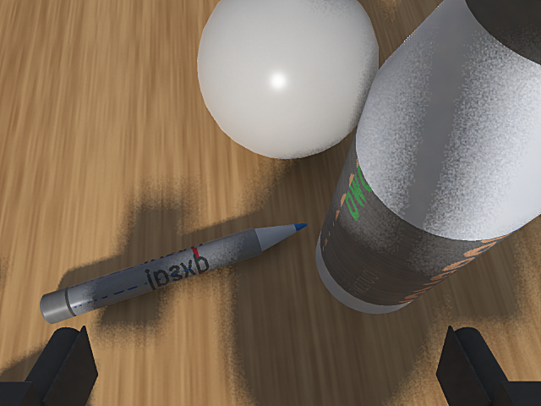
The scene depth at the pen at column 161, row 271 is 6 in.
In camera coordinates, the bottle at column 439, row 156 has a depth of 2.8 in.
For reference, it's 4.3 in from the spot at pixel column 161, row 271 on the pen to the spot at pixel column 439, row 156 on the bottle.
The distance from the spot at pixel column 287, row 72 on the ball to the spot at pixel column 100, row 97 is 4.2 in.
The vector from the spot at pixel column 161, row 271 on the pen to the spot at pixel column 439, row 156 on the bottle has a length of 4.3 in.
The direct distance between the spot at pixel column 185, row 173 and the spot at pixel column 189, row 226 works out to 0.9 in.
